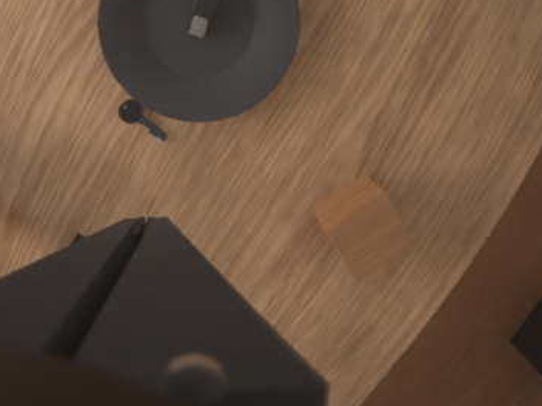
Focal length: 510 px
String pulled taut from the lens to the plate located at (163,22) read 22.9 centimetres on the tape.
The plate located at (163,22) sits 22.9 centimetres from the camera.
